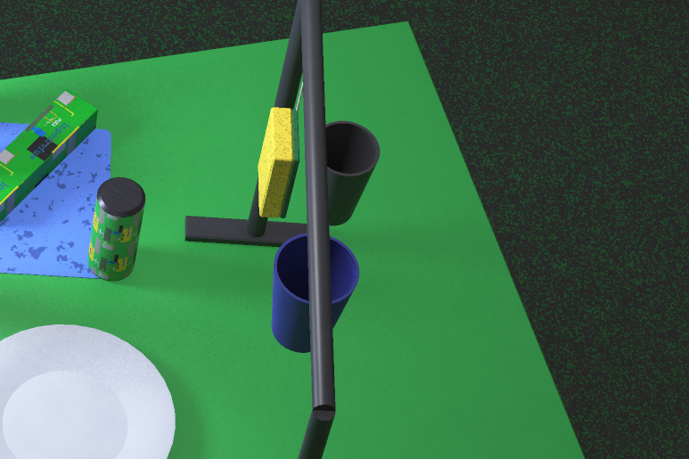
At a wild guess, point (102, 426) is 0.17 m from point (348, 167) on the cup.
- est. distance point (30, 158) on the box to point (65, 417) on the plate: 0.32 m
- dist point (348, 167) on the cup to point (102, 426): 0.43 m
